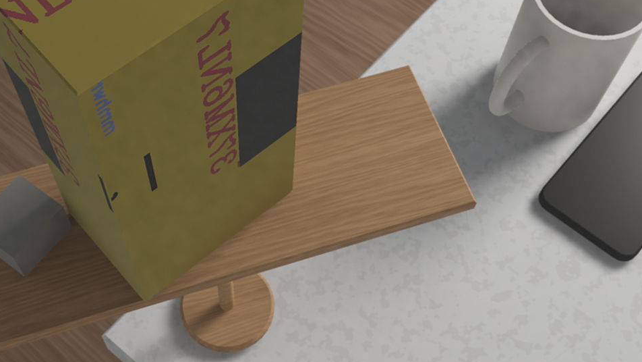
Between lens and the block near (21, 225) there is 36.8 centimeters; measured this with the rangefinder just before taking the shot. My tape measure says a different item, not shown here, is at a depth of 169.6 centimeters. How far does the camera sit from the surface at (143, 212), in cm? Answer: The camera is 31.5 centimeters from the surface at (143, 212).
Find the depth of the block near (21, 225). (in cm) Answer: The camera is 36.8 centimeters from the block near (21, 225).
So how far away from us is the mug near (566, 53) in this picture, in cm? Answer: 53.6 centimeters.
